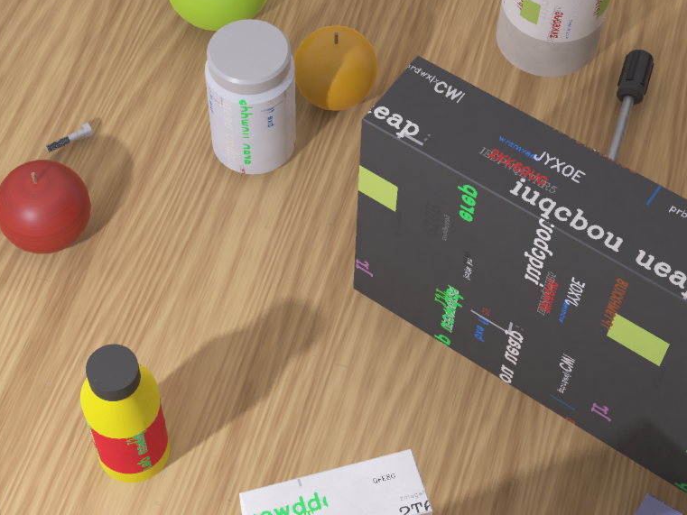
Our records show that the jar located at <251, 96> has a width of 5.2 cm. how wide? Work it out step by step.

True span = 5.2 cm (as stated)
No estimate is needed, so the answer is 5.2 cm.
